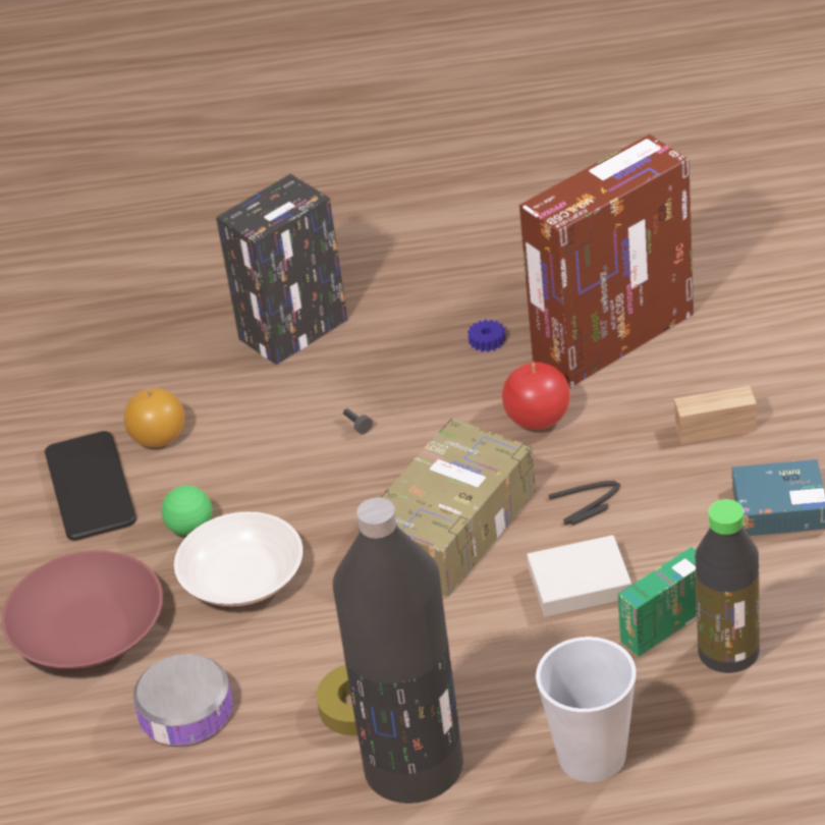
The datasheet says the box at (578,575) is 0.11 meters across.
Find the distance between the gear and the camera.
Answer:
about 3.34 meters
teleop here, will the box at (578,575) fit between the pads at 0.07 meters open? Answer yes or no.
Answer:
no
